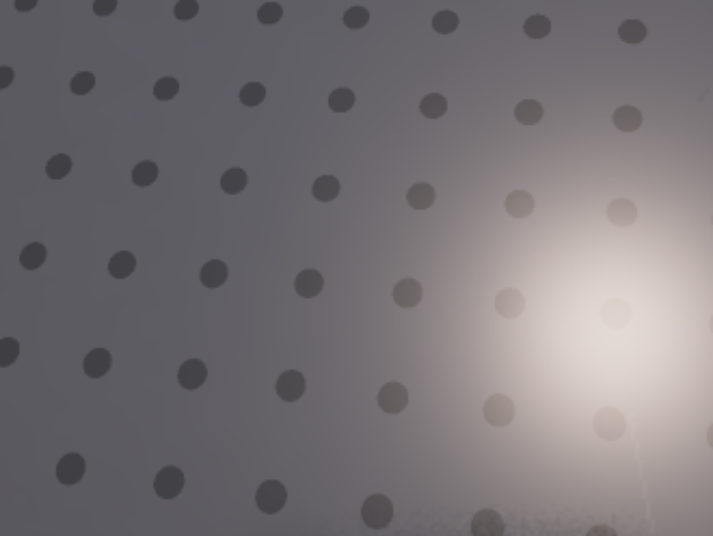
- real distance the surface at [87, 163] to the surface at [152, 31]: 2.5 cm
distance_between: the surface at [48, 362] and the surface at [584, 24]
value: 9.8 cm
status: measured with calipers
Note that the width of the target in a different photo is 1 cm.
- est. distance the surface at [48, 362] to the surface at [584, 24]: 9.8 cm
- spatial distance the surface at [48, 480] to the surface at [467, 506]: 6.1 cm
